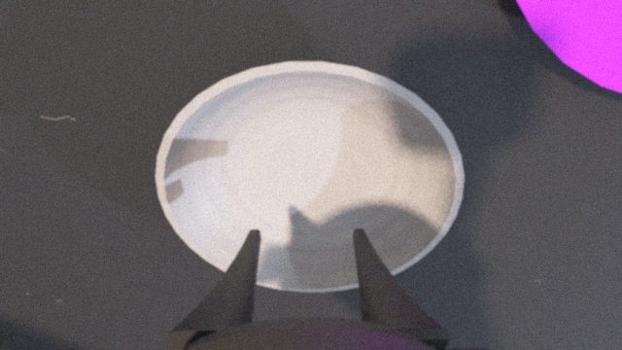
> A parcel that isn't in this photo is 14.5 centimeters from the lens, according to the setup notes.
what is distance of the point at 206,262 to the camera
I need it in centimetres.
20.9
